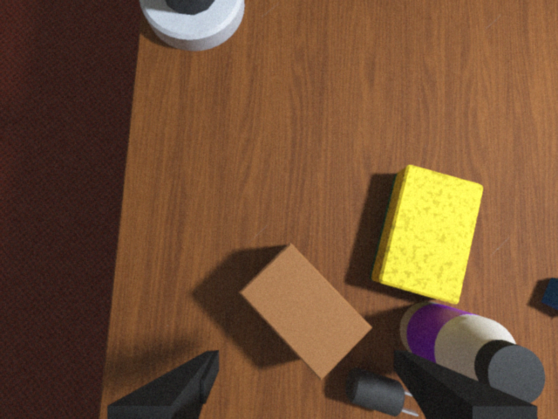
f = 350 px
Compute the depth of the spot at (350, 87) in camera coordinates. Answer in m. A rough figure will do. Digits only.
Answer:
0.32
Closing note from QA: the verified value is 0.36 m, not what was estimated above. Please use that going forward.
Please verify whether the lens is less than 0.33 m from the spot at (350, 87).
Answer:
nope
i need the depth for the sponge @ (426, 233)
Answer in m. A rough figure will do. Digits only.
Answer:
0.31
